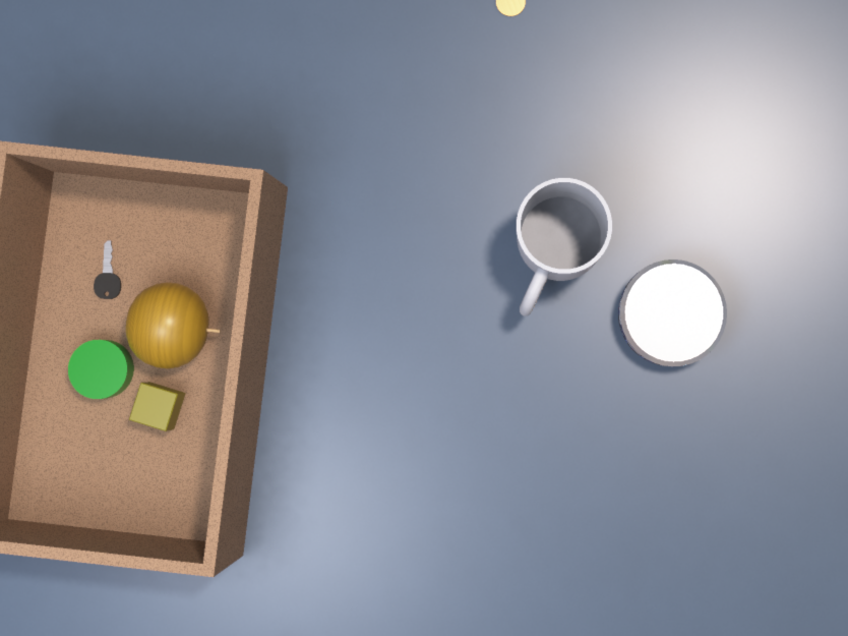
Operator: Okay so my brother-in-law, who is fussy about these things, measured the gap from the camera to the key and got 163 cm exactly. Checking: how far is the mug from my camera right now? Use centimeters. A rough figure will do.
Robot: 164
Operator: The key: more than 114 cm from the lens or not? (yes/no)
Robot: yes
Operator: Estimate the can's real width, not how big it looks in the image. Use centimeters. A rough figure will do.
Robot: 11
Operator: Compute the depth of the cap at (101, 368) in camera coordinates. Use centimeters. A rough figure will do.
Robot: 160
